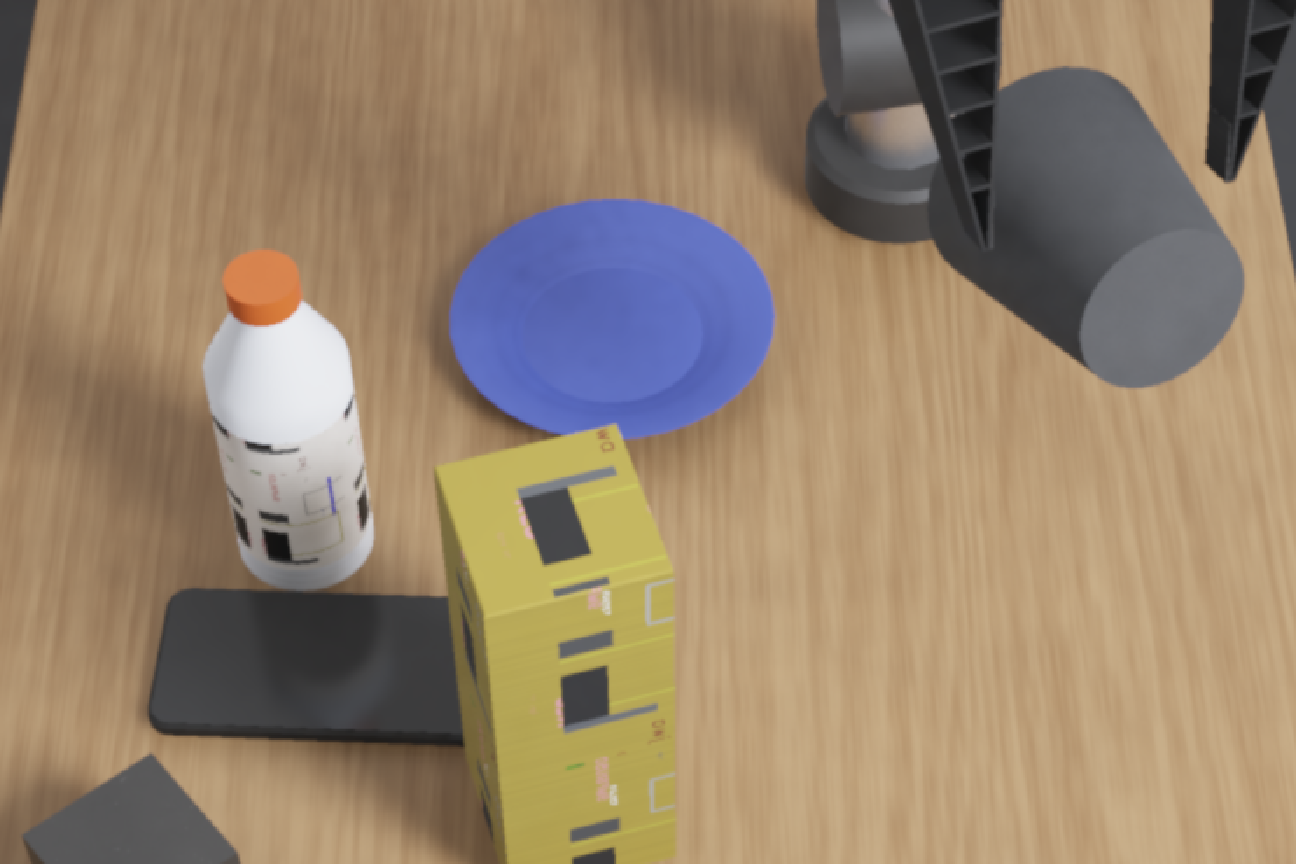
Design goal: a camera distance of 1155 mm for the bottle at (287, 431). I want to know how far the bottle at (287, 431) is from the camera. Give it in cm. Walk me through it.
Physical span ≈ 5.9 cm
Edge pixels: (215, 434), (356, 406)
Apparent span = sqrt((356 - 215)^2 + (434 - 406)^2) = 144 px
Focal length ≈ 2850 px
Depth = focal length * physical span / apparent span = 2850 * 5.9 / 144 = 116.8 cm
